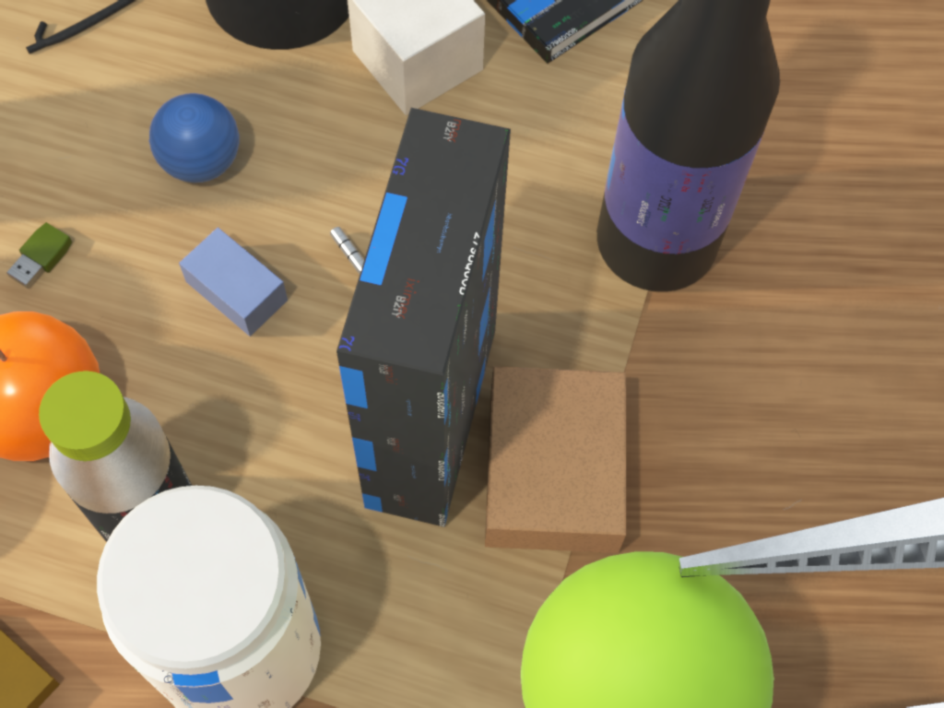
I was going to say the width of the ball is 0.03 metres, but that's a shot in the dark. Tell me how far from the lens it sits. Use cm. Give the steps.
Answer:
Physical size ≈ 4.1 cm
Edges: (149, 137), (238, 137)
Size in pixels = 238 − 149 = 89 px
Focal length ≈ 1420 px
Distance from the camera = focal length × physical size ÷ size in pixels = 1420 × 4.1 ÷ 89 = 65.4 cm
